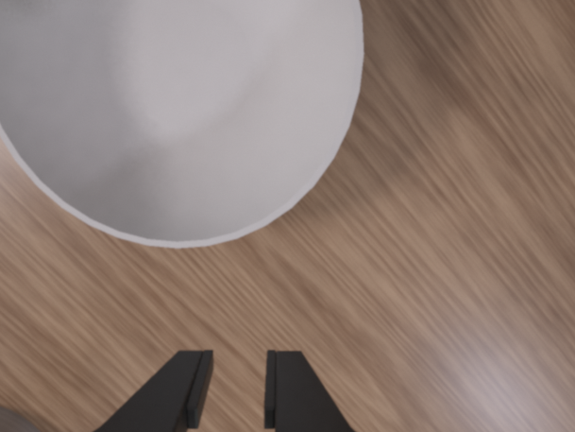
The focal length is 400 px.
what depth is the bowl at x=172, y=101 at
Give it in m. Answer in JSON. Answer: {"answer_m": 0.2}
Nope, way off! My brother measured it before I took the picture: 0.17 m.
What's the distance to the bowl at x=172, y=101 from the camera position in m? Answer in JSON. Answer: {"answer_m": 0.17}
